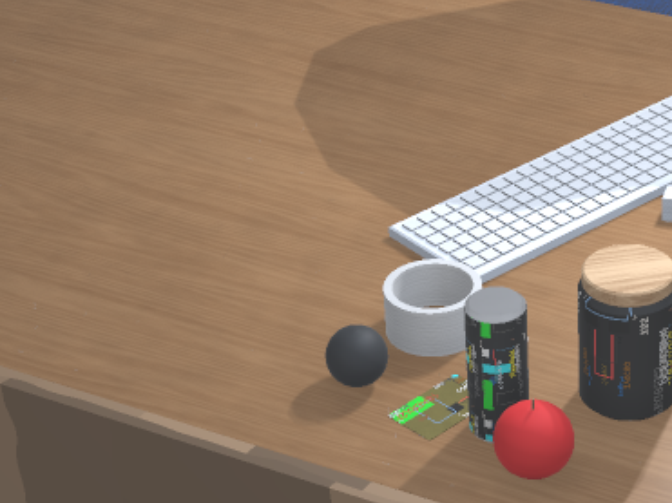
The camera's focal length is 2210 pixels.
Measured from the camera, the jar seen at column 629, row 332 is 1.9 metres away.
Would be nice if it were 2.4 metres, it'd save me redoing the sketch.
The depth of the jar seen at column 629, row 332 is 1.9 metres.
